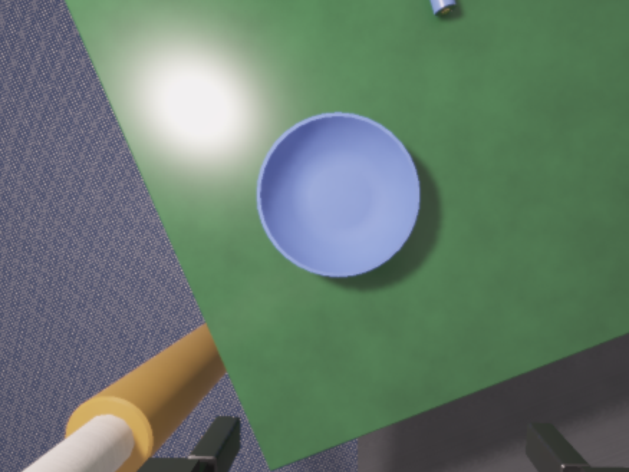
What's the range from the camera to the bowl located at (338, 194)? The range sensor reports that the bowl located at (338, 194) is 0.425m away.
0.425m
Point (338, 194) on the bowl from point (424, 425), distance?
0.716m
